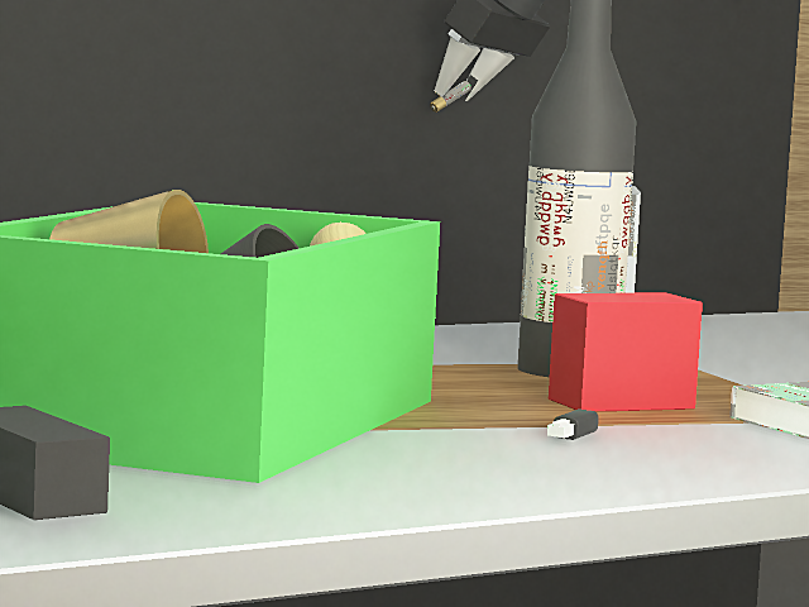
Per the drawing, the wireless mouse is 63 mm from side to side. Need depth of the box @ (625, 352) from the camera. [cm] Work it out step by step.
Actual span: about 9.8 cm
Opposite edges: (551, 352), (698, 352)
Apparent span = 698 - 551 = 147 px
Focal length: about 2200 px
Depth = focal length * actual span / apparent span = 2200 * 9.8 / 147 = 146.7 cm
